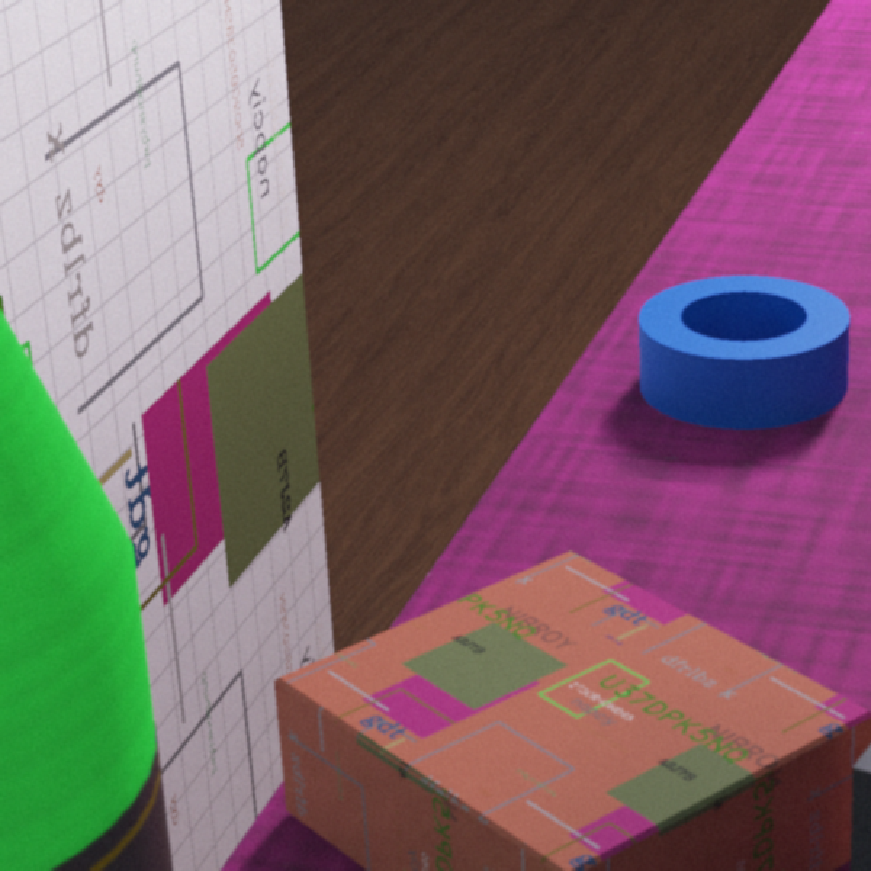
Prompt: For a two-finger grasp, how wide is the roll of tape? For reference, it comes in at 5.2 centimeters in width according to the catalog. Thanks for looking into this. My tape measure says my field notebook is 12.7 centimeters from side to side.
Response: 5.2 centimeters

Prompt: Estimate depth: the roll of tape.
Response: 60.6 centimeters

